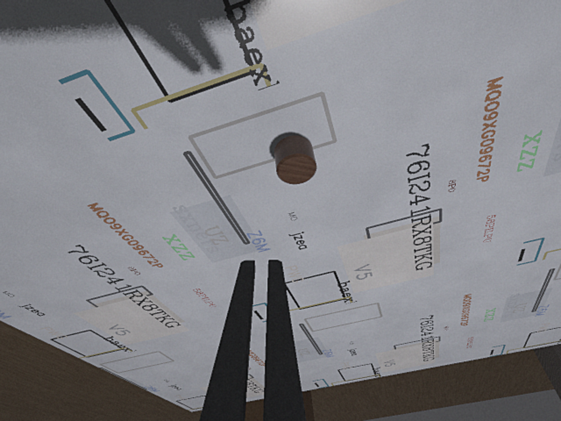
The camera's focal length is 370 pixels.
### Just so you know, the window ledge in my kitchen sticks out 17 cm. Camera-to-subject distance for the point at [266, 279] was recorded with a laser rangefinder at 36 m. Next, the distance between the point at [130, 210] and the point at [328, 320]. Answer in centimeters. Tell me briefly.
About 26.7 cm, straight-line.

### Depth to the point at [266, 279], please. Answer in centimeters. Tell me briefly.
That 36 m doesn't fit this picture. I'd estimate 35.8 cm.

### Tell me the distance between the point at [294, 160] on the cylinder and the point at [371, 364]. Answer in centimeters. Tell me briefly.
Straight line: 44.5 cm.

